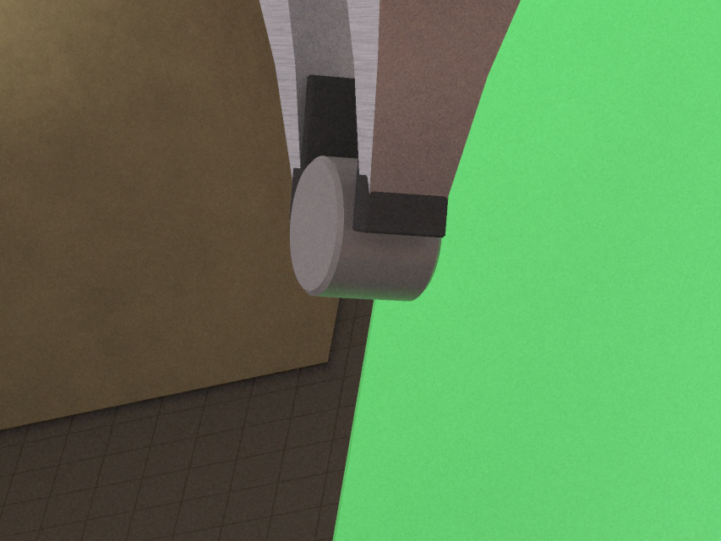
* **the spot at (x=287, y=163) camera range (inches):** 107.9
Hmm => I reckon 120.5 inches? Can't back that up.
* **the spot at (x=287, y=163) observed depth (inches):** 107.9
